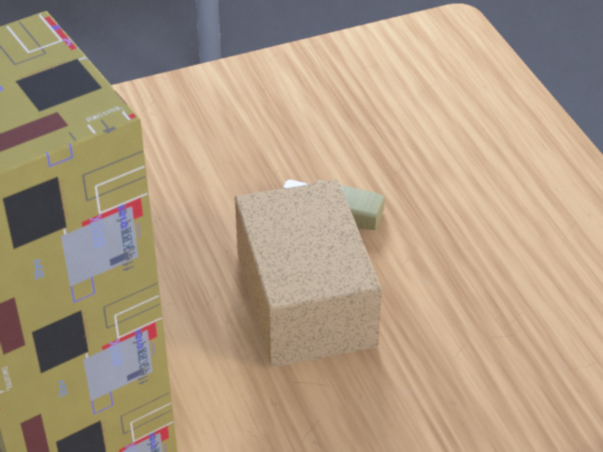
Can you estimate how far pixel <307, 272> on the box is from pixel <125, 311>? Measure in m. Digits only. 0.127
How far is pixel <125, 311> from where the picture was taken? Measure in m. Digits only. 0.478
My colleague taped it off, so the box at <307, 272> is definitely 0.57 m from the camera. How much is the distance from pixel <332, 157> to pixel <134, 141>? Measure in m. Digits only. 0.275
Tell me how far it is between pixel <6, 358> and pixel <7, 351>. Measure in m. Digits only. 0.003
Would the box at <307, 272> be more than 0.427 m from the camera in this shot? yes
